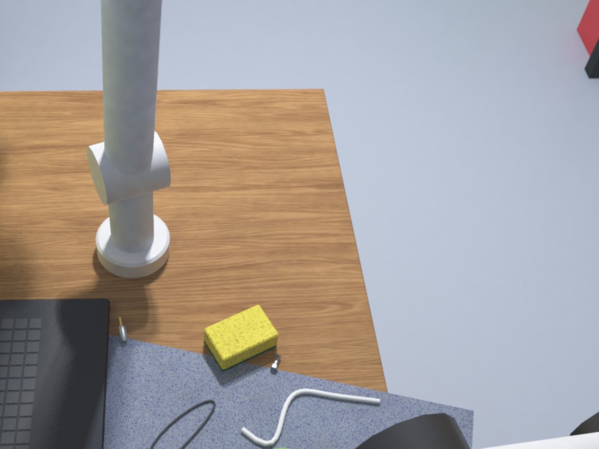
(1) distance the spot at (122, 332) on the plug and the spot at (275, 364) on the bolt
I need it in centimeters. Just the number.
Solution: 21.9
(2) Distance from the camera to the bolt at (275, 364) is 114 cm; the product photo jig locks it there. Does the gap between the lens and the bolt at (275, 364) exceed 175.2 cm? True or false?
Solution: false
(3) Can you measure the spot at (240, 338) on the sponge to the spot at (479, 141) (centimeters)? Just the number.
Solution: 131
